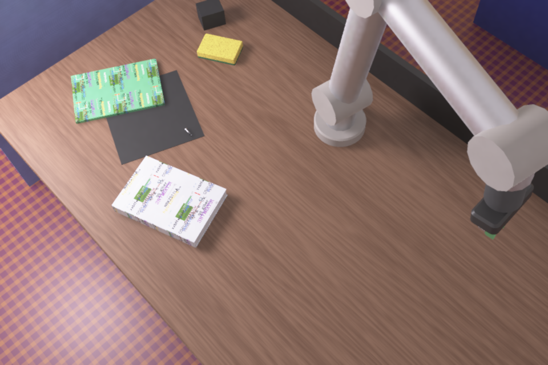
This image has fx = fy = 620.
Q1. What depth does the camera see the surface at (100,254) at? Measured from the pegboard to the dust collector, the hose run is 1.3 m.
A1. 2.176 m

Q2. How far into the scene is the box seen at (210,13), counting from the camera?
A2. 1.822 m

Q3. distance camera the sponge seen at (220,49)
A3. 1.791 m

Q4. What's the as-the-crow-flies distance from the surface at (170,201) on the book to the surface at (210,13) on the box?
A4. 0.612 m

